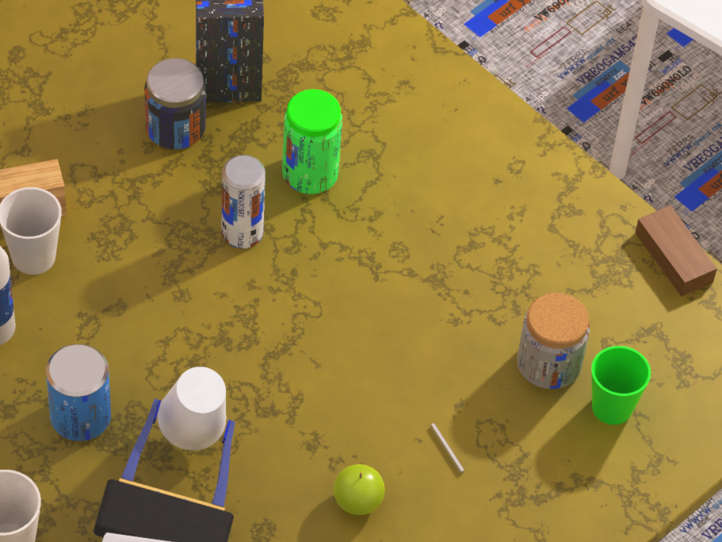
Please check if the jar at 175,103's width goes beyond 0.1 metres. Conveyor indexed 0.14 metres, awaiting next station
no
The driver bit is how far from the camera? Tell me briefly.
The camera sees the driver bit at a depth of 3.25 metres.
